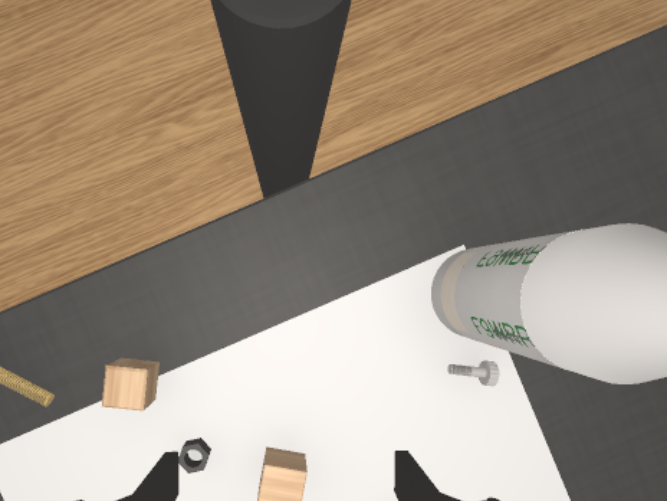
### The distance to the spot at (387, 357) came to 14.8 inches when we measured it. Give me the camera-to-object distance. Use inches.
14.8 inches

